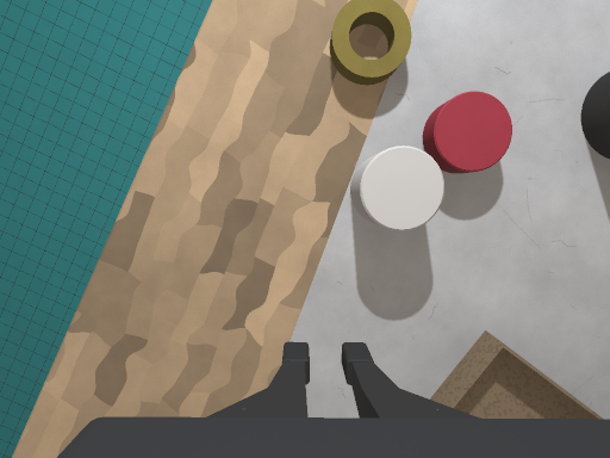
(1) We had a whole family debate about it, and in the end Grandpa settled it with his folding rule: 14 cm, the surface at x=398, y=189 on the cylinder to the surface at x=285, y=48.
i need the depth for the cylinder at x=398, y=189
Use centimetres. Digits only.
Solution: 24.6
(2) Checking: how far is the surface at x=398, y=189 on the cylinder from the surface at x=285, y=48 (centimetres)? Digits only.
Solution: 14
